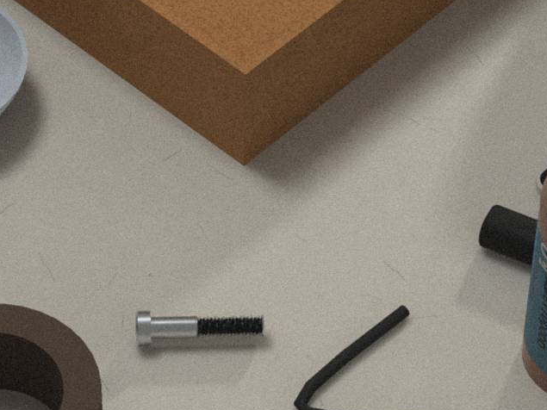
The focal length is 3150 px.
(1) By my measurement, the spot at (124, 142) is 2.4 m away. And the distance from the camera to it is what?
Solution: 2.4 m.
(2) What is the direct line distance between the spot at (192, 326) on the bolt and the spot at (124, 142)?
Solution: Straight line: 0.2 m.
